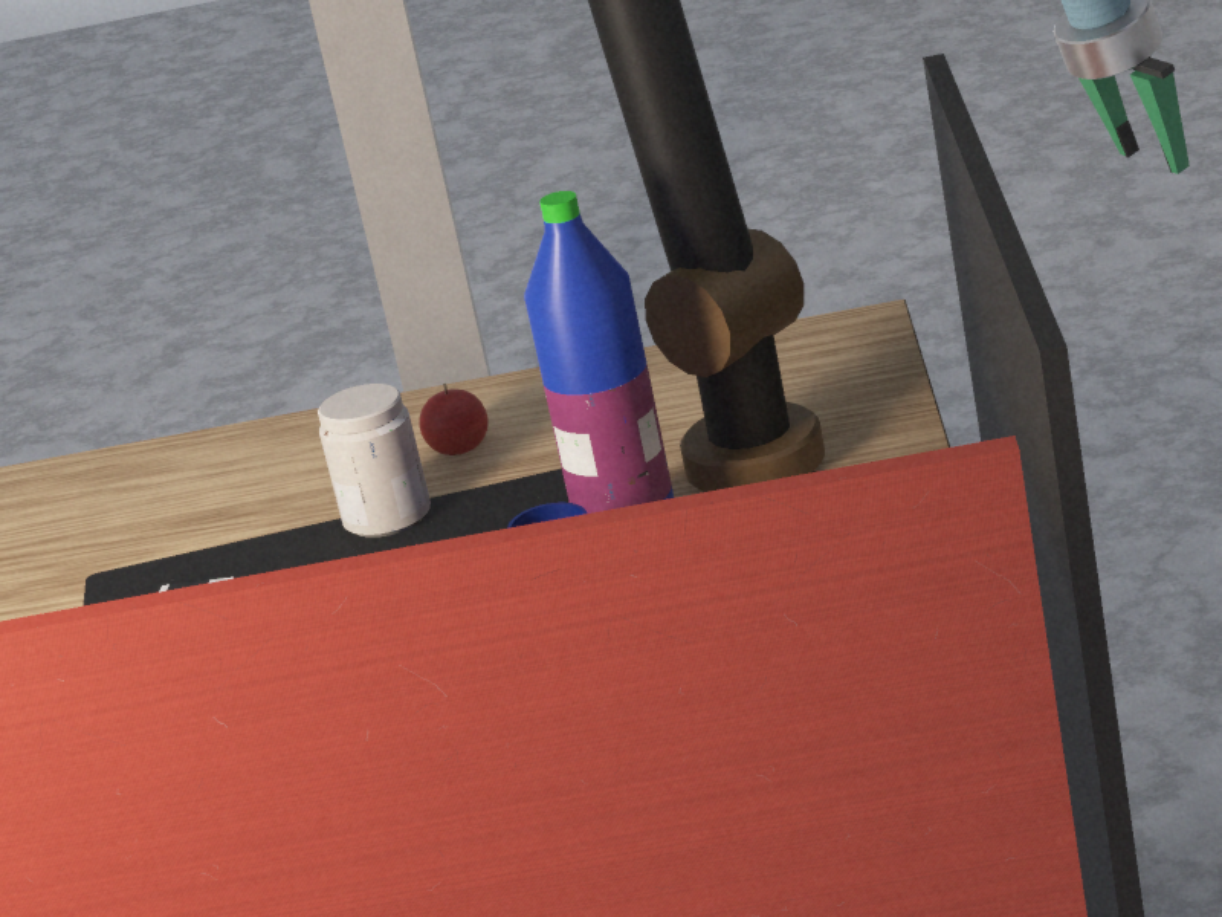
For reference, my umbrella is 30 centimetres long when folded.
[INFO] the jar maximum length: 13 centimetres
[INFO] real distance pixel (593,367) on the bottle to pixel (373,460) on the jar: 27 centimetres
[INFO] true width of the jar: 8 centimetres
